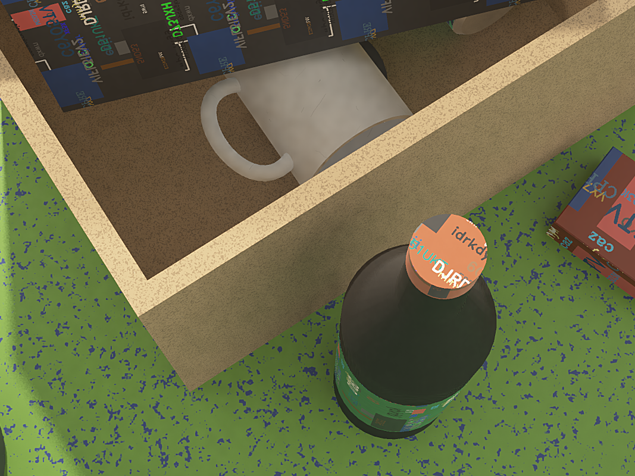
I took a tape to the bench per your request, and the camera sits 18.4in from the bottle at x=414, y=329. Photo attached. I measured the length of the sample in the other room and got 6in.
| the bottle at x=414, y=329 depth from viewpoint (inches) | 18.4 |
